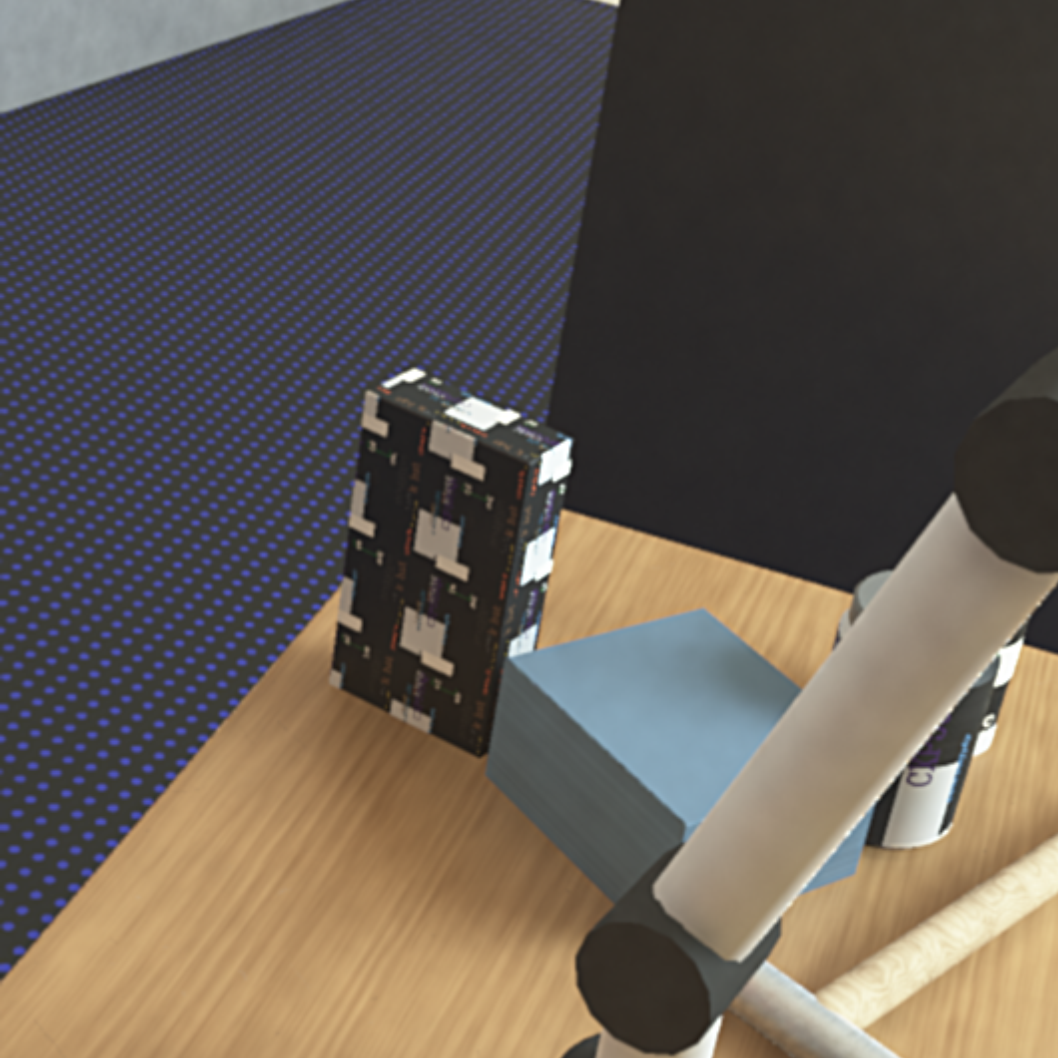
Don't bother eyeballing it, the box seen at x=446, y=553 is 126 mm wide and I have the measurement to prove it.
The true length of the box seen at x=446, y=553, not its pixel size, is 217 mm.
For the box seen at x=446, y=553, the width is 126 mm.
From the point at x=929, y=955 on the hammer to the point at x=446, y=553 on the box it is 373 mm.
